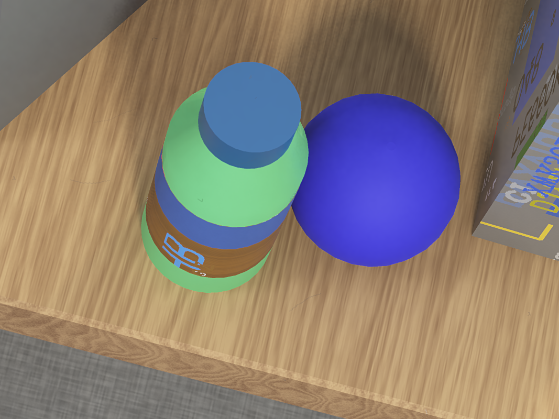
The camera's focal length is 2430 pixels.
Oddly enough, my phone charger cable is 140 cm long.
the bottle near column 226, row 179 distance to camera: 75 cm
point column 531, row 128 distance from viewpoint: 78 cm
